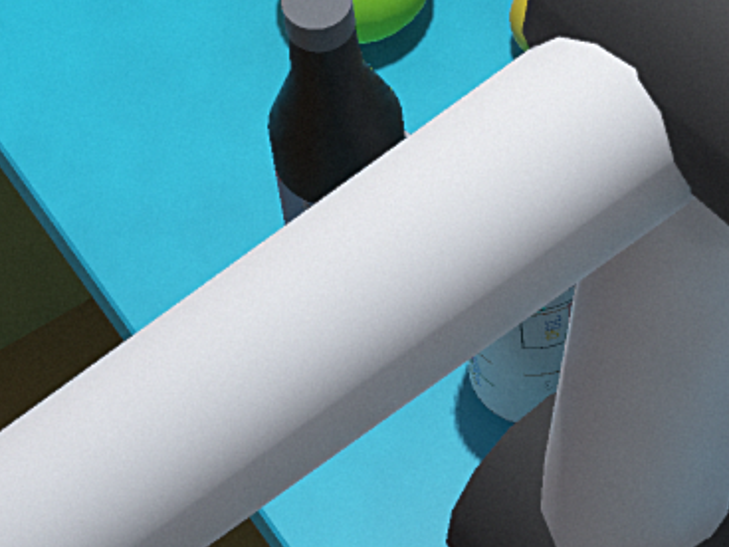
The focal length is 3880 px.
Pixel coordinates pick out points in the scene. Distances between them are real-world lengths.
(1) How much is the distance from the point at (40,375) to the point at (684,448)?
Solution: Straight-line distance, the point at (40,375) to the point at (684,448): 1.07 m.
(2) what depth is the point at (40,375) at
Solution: In camera coordinates, the point at (40,375) has a depth of 2.53 m.
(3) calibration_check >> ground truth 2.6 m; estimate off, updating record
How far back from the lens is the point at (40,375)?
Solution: The point at (40,375) is at a depth of 2.6 m.
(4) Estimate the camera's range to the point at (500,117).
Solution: Measured from the camera, the point at (500,117) is 1.41 m away.
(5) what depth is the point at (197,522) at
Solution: The z-distance from the camera to the point at (197,522) is 1.44 m.
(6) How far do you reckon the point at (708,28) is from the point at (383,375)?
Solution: The vector from the point at (708,28) to the point at (383,375) has a length of 0.18 m.
